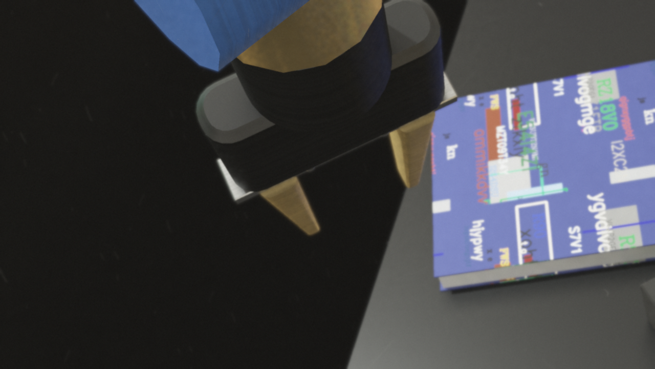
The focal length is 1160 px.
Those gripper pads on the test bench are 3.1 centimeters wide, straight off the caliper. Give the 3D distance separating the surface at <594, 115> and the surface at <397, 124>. 33.5 centimeters
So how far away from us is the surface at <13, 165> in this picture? 96.5 centimeters
